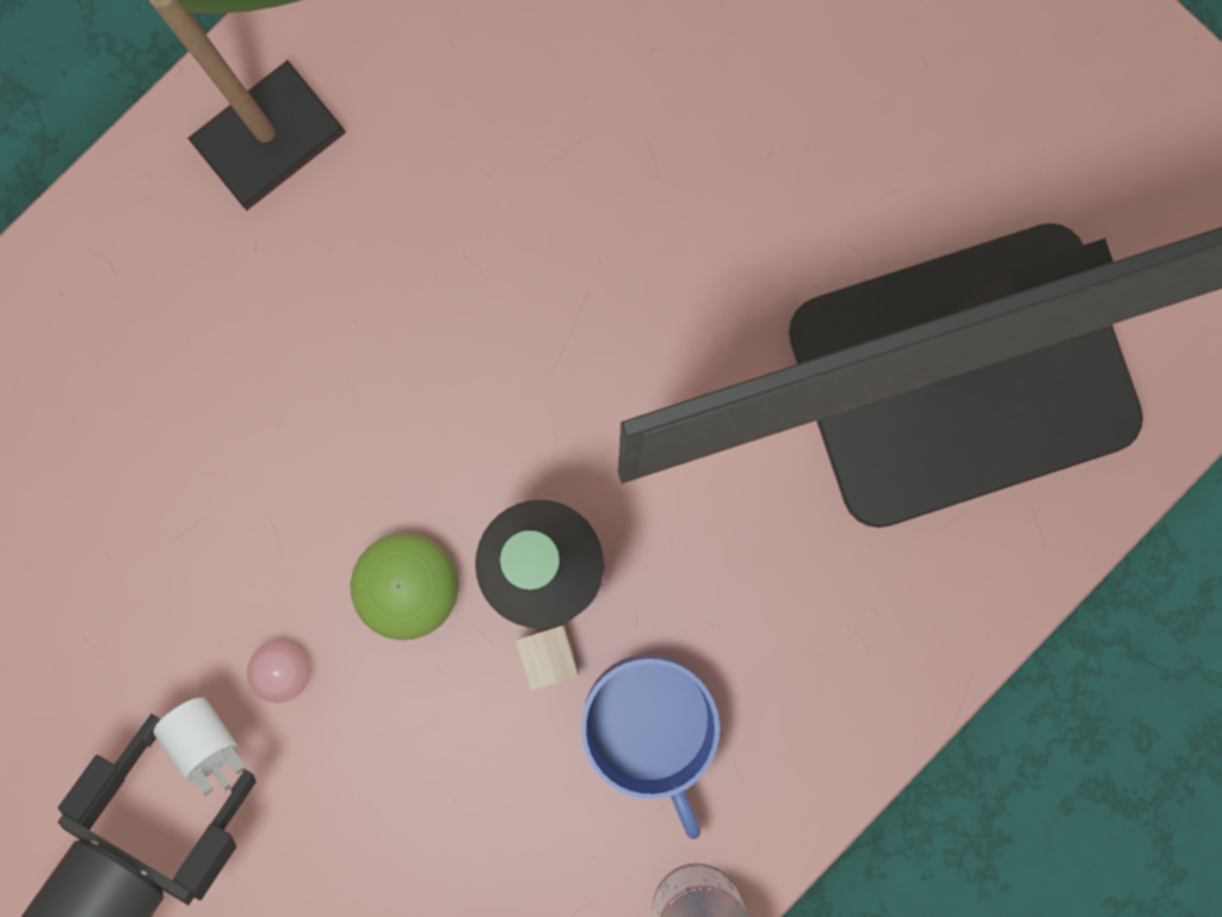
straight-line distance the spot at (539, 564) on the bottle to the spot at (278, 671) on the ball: 33 cm.
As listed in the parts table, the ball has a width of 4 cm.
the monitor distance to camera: 111 cm.
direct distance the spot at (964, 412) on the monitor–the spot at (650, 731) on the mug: 30 cm.
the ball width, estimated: 4 cm.
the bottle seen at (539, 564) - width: 7 cm.
